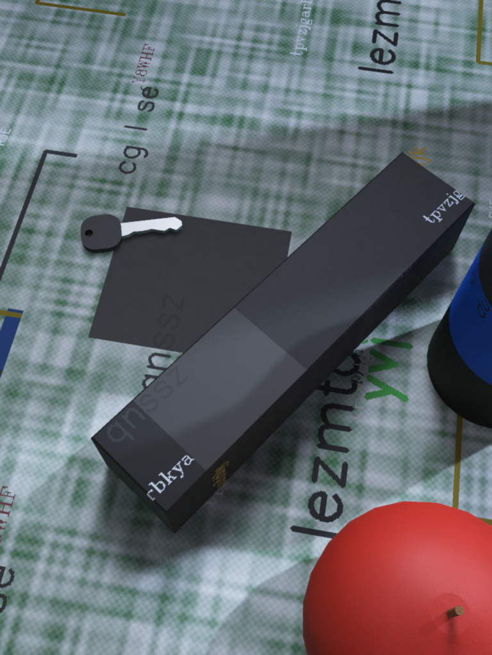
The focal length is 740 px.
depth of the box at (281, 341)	29.7 centimetres.
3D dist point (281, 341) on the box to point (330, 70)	19.3 centimetres.
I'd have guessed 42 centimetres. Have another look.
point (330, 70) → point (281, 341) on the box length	19.3 centimetres.
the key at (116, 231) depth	36.2 centimetres.
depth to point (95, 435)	27.9 centimetres.
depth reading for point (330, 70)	41.4 centimetres.
